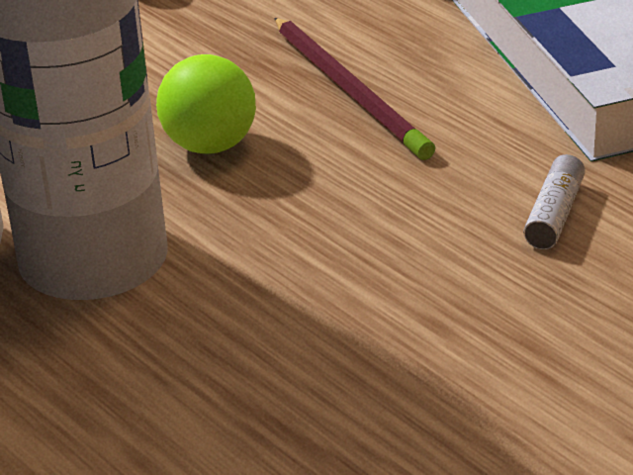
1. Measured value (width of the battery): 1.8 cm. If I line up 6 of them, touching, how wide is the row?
10.8 cm
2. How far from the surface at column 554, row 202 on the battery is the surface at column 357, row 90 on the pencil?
~16.9 cm
